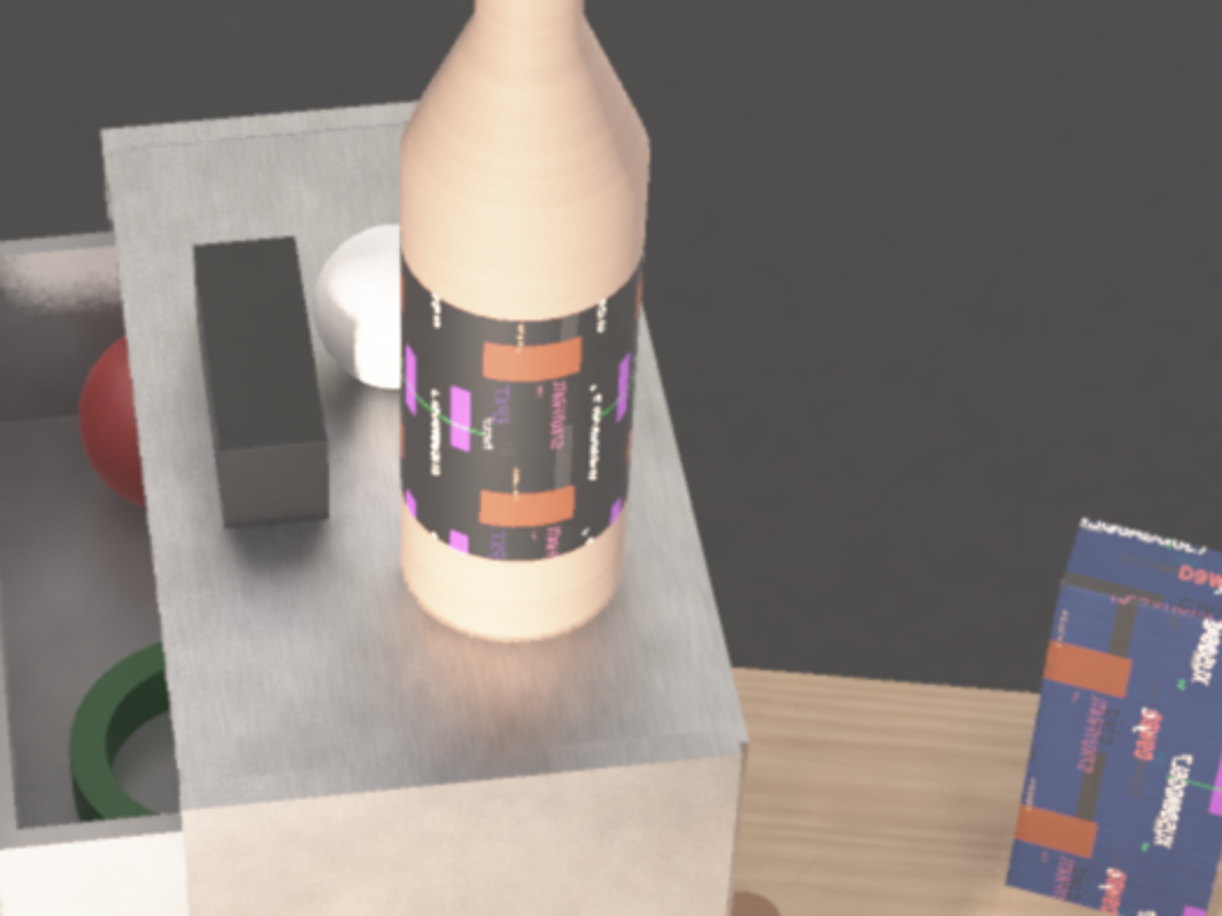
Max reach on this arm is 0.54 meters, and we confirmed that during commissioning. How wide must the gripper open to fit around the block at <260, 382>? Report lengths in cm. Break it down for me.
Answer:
Distance from the camera ~ 134.9 cm
Edge pixels: (207, 388), (316, 374)
Size in the image = sqrt((316 - 207)**2 + (388 - 374)**2) = 110 px
Focal length ~ 3960 px
Real size = distance from the camera * size in the image / focal length = 134.9 * 110 / 3960 = 3.7 cm
